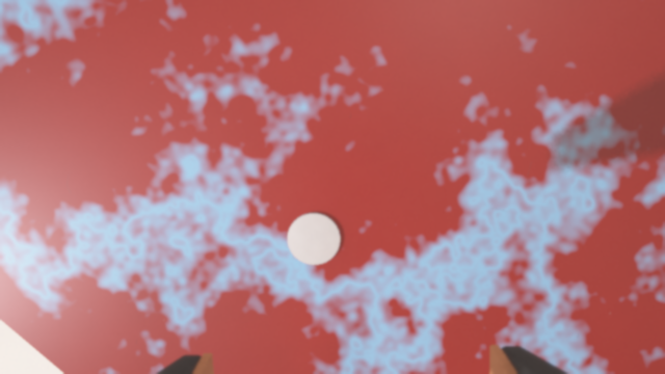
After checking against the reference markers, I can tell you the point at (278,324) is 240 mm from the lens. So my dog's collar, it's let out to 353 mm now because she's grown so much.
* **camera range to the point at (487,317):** 237 mm
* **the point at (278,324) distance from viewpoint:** 240 mm
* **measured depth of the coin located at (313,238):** 231 mm
